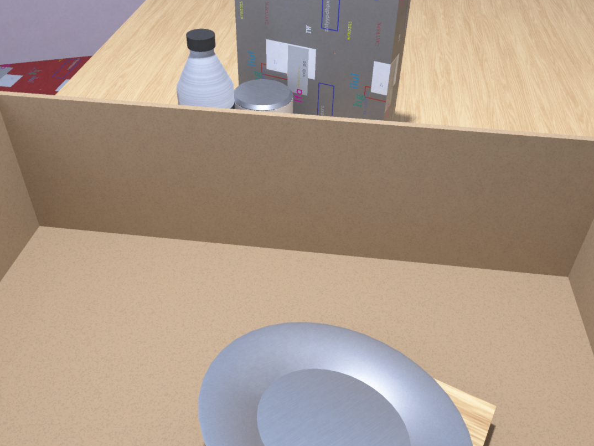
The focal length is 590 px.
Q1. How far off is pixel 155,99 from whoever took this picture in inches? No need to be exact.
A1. 36 inches

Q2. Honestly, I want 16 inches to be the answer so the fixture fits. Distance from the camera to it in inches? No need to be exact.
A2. 36 inches

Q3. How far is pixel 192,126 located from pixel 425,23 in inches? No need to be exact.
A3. 30 inches

